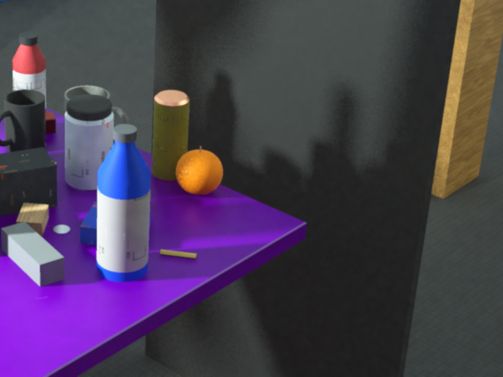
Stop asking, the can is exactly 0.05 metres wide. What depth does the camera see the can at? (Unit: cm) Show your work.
Physical span = 5.0 cm (your figure)
Edges: (152, 135), (187, 136)
Span in pixels = √((187 − 152)² + (136 − 135)²) = 35 px
Focal length ≈ 1210 px
Distance from the camera = focal length × physical span / span in pixels = 1210 × 5.0 / 35 = 172.9 cm
